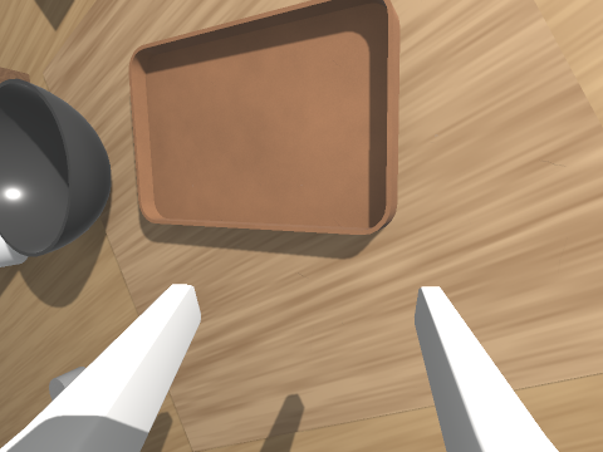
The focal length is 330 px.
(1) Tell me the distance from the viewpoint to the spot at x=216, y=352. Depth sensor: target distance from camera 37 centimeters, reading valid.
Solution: 37 centimeters.
